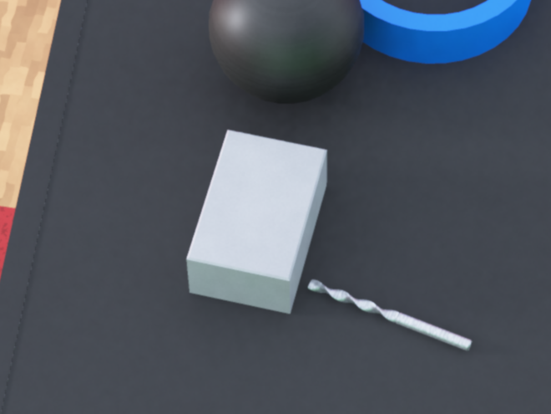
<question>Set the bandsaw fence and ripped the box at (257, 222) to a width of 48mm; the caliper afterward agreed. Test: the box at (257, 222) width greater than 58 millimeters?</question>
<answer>no</answer>
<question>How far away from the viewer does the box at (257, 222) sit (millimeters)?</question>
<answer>That's 903 millimeters.</answer>
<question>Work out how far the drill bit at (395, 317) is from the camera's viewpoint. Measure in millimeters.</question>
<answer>It's 909 millimeters away.</answer>
